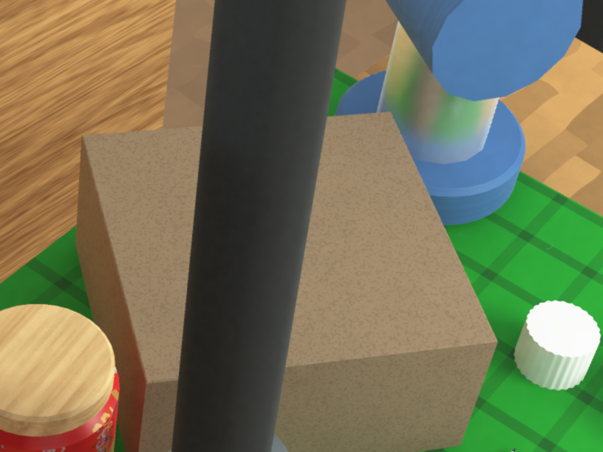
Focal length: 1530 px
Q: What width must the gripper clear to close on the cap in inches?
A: I'd estimate 1.8 inches.
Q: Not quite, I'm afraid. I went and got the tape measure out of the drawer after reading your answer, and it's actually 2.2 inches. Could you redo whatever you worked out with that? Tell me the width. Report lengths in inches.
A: No need to estimate: it's 2.2 inches.
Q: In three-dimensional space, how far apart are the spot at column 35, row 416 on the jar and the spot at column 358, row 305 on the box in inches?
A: 9.9 inches
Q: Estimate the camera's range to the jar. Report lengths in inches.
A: 35.6 inches from the camera.
